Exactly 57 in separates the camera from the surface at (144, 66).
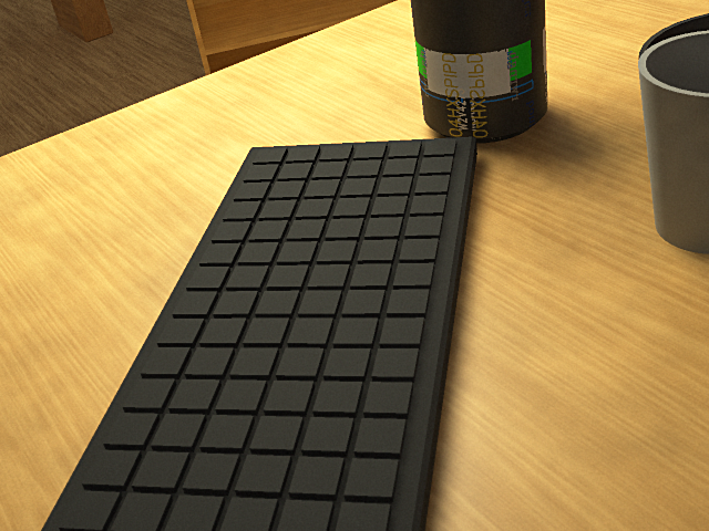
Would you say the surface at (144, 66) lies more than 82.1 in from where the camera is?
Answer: no
